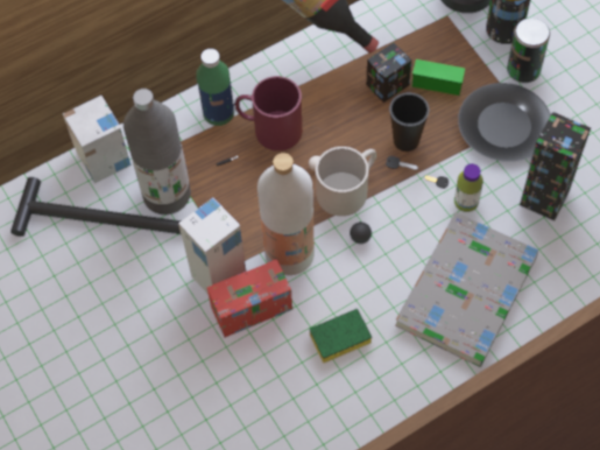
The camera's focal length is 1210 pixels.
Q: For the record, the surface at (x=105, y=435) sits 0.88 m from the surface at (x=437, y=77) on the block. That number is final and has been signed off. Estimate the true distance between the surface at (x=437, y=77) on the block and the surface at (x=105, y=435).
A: From what you told me, 0.88 m.
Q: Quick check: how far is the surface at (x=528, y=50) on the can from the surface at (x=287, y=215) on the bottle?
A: I get 0.6 m.
